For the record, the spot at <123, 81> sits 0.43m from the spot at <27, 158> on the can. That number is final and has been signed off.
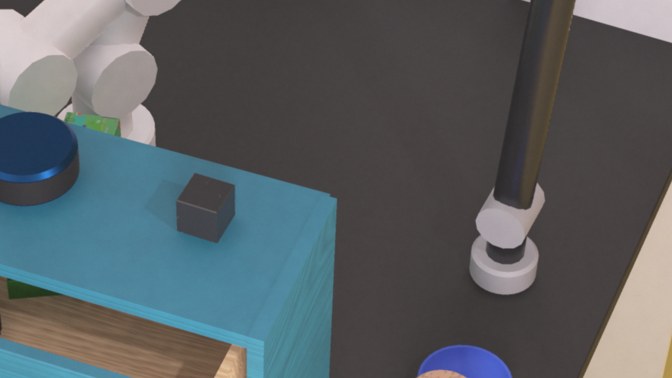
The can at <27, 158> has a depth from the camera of 1.22m.
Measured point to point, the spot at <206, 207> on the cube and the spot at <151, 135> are 0.53m apart.
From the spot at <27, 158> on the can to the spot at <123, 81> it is 0.43m.
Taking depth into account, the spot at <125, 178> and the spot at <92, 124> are 0.29m apart.
